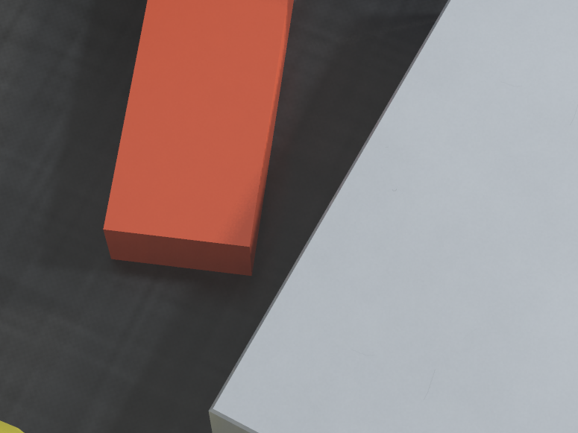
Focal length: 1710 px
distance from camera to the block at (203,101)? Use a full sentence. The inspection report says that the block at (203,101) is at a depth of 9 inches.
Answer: The block at (203,101) has a depth from the camera of 9 inches.
